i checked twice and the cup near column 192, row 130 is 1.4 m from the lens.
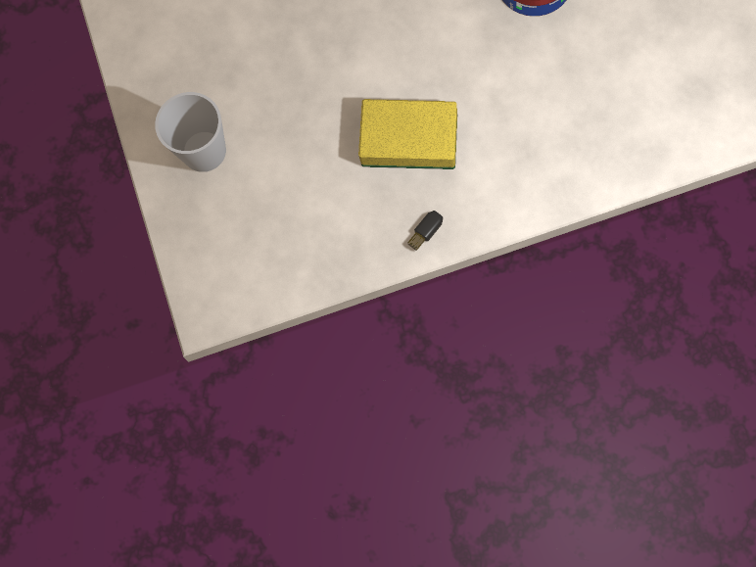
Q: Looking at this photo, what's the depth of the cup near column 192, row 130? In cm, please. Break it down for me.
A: Distance from the camera ≈ 140.0 cm (given)
Answer: 140.0 cm
